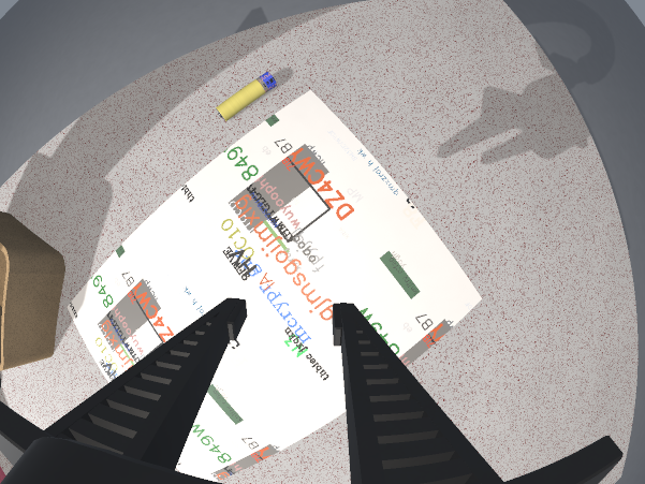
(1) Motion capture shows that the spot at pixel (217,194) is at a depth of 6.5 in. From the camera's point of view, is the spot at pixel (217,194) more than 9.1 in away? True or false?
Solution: false
